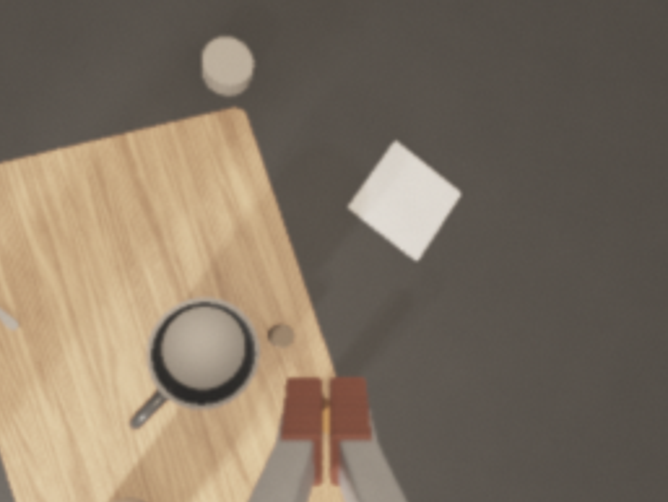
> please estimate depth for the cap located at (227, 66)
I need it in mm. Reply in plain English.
The cap located at (227, 66) sits 427 mm from the camera.
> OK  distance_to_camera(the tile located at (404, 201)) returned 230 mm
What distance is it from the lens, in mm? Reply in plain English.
The tile located at (404, 201) sits 230 mm from the camera.
